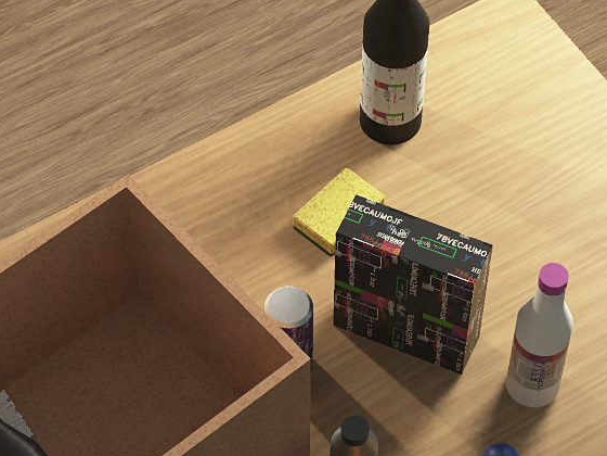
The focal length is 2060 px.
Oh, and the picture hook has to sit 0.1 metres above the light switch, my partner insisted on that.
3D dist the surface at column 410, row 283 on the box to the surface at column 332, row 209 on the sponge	0.2 metres
